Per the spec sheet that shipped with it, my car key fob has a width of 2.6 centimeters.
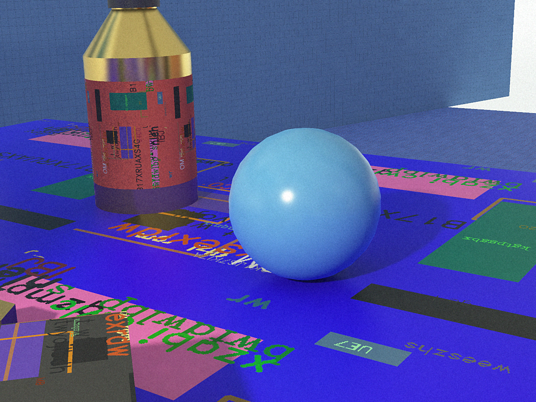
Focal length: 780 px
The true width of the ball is 6.4 centimeters.
